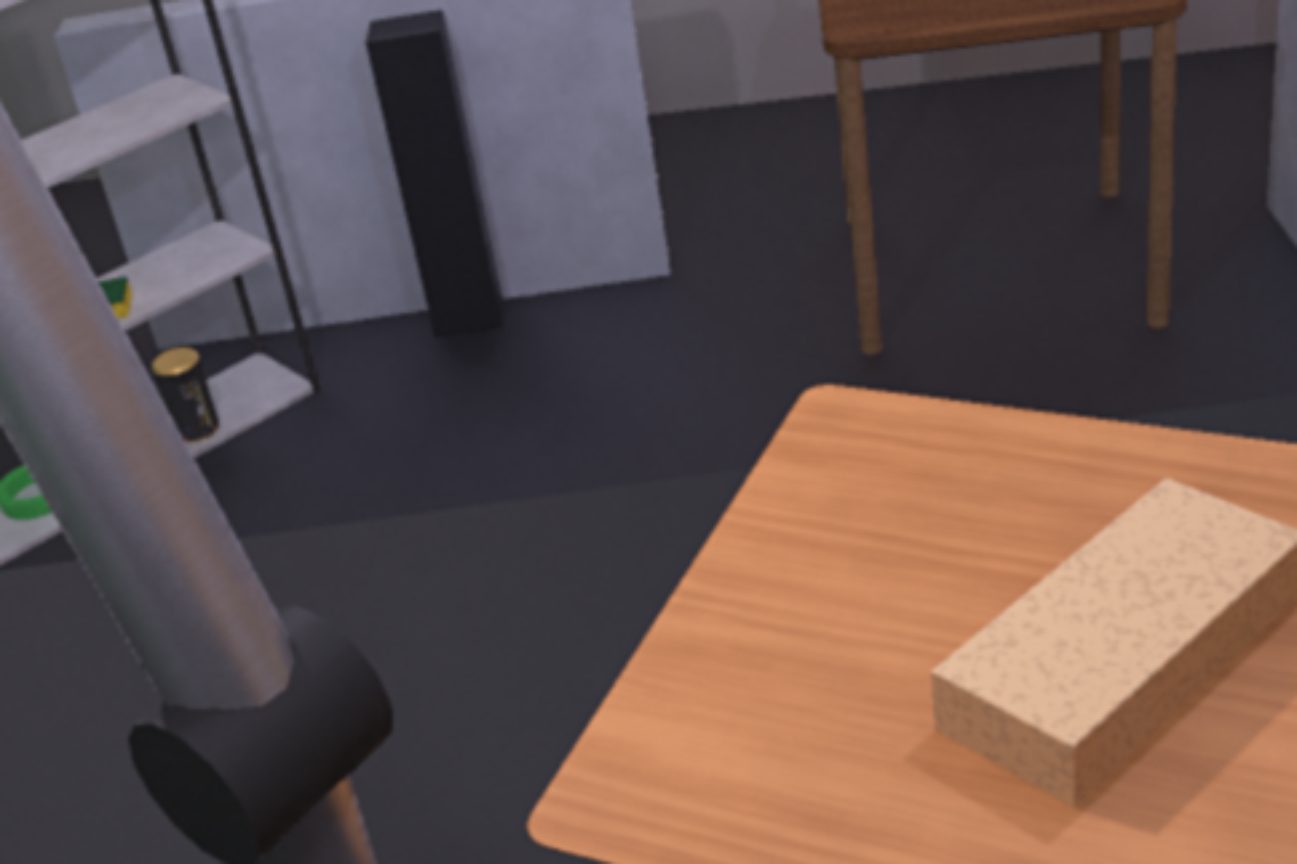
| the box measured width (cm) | 7.3 |
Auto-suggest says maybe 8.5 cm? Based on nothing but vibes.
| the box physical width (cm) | 7.3 |
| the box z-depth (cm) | 71.6 |
